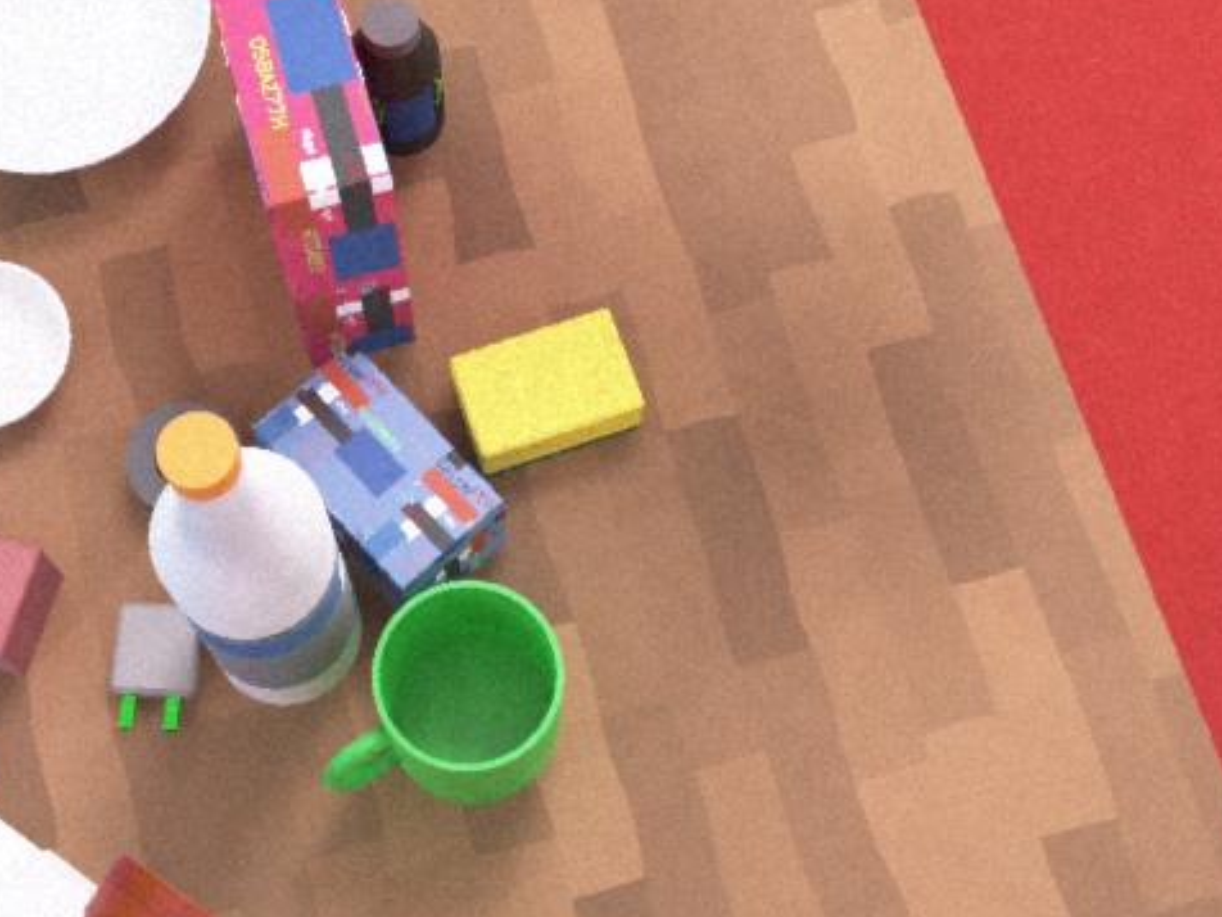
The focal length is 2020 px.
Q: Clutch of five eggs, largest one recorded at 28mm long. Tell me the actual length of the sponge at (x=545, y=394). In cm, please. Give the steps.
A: Depth ≈ 104.1 cm
Edge pixels: (463, 419), (626, 366)
Span in pixels = √((626 − 463)² + (419 − 366)²) = 171 px
Physical span = depth × span in pixels ÷ focal length = 104.1 × 171 ÷ 2020 = 8.8 cm
